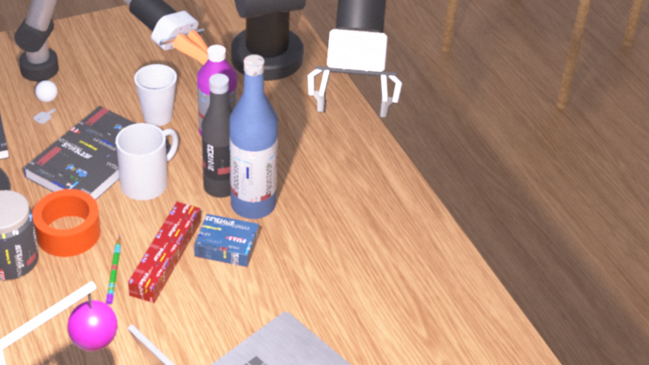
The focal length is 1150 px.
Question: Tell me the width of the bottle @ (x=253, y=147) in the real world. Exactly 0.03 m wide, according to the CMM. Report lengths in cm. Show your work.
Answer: Actual span: about 3.0 cm, as given
So the width is 3.0 cm.
